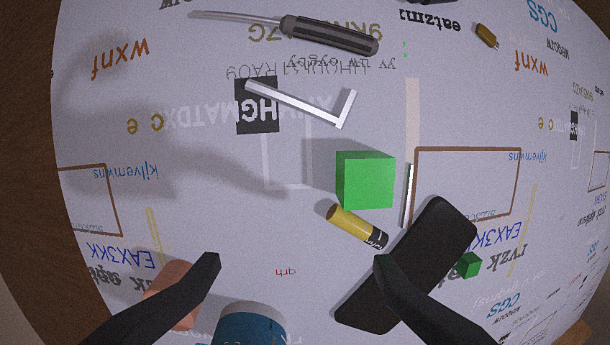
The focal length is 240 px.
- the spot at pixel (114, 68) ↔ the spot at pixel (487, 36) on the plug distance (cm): 31.2
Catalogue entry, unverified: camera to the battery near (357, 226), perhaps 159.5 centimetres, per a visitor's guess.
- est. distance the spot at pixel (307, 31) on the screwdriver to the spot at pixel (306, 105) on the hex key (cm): 4.8
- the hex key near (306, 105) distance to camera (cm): 14.7
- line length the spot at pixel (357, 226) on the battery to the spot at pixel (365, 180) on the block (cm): 4.2
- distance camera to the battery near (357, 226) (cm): 16.1
